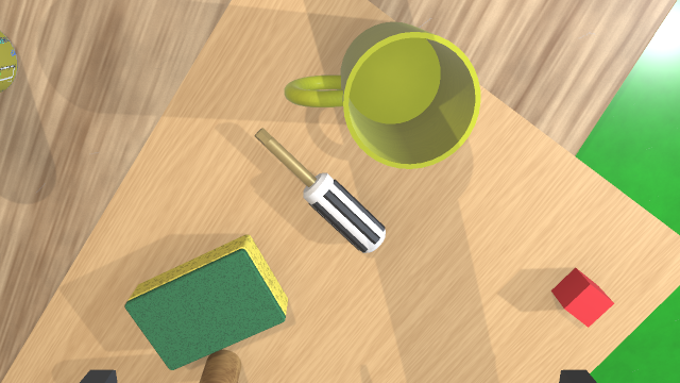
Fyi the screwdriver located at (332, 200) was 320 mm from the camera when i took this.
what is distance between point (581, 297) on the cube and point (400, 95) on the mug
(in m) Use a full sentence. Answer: The direct distance between point (581, 297) on the cube and point (400, 95) on the mug works out to 0.17 m.
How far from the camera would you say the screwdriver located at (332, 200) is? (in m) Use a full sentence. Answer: The screwdriver located at (332, 200) has a depth from the camera of 0.32 m.
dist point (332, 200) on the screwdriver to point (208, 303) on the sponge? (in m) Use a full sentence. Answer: The Euclidean distance from point (332, 200) on the screwdriver to point (208, 303) on the sponge measures 0.1 m.
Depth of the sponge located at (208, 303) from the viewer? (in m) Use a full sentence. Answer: The depth of the sponge located at (208, 303) is 0.337 m.
